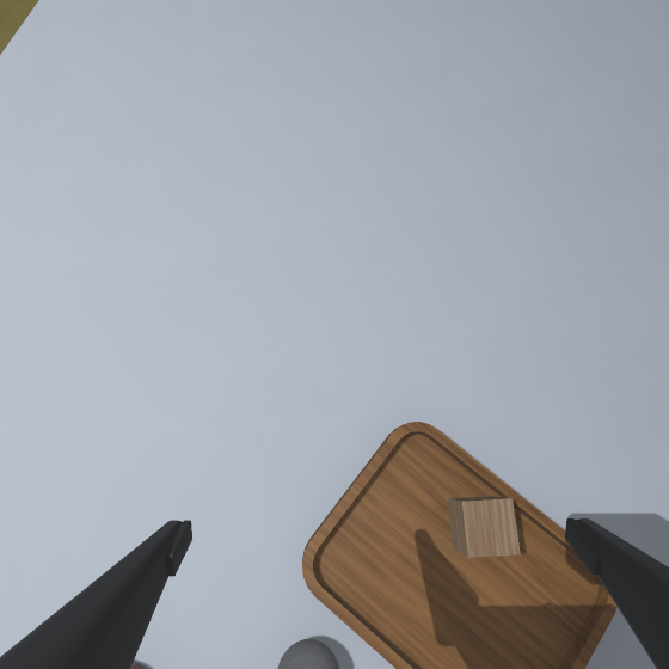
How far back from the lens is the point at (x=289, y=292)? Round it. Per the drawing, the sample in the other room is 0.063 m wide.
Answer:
About 0.42 m.
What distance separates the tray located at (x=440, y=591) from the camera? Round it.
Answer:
About 0.36 m.
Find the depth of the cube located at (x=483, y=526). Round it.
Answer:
About 0.34 m.
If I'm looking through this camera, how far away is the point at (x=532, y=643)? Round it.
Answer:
About 0.35 m.
